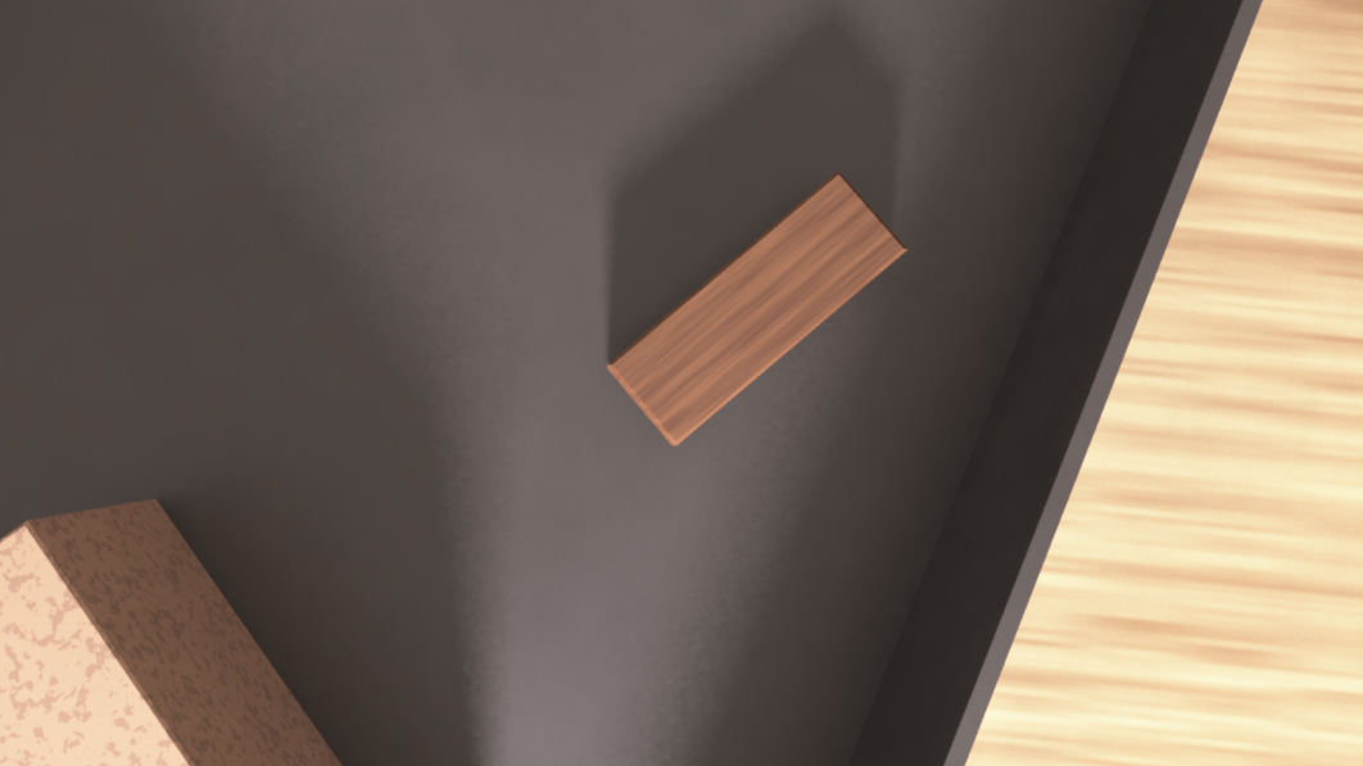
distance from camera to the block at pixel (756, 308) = 340 millimeters.
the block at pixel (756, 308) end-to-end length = 85 millimeters.
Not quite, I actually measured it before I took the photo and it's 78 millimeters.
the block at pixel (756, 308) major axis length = 78 millimeters.
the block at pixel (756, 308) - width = 27 millimeters.
